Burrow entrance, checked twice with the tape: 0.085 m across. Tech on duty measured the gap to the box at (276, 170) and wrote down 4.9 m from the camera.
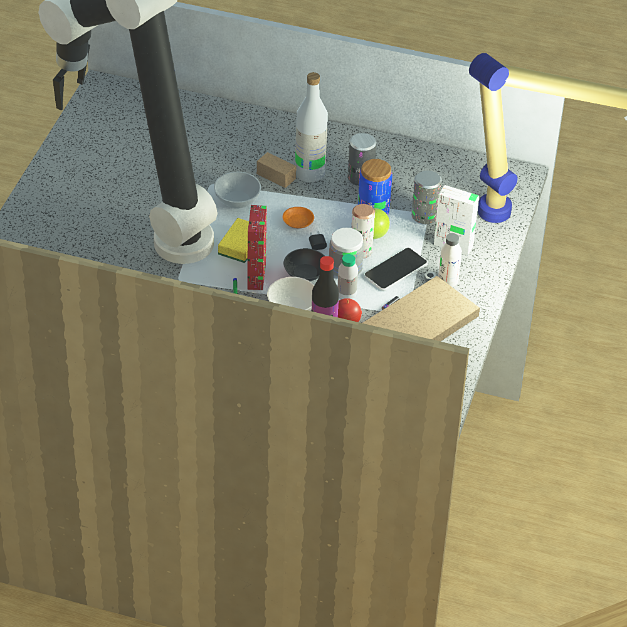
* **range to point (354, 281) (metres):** 4.6
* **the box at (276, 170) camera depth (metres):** 4.9
